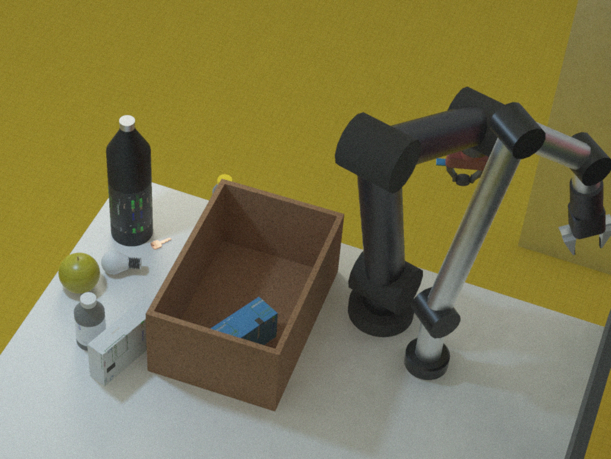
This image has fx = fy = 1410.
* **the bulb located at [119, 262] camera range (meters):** 2.83
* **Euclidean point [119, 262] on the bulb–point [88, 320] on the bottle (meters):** 0.2
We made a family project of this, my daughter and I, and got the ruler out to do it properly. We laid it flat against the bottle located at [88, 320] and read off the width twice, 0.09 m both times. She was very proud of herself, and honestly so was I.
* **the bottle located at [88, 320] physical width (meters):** 0.09
